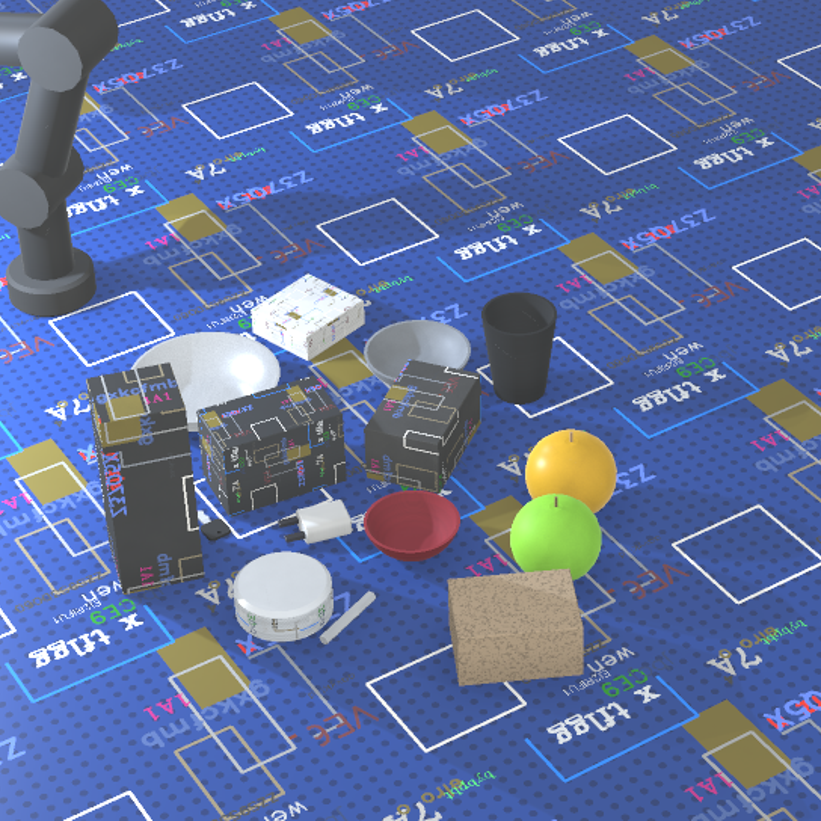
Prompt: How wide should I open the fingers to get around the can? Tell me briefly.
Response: Just about 0.08 meters.

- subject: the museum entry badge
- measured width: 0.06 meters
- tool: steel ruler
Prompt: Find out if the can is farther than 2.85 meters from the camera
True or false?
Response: false

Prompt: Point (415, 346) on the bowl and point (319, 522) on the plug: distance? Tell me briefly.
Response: Straight line: 0.3 meters.

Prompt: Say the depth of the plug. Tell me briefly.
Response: Estimated at 2.08 meters.

